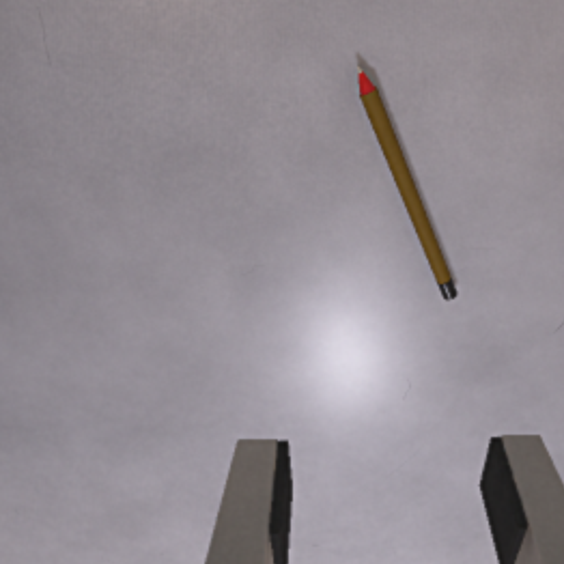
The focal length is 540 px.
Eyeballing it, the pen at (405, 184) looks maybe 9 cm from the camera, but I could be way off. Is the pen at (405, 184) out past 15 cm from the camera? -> yes
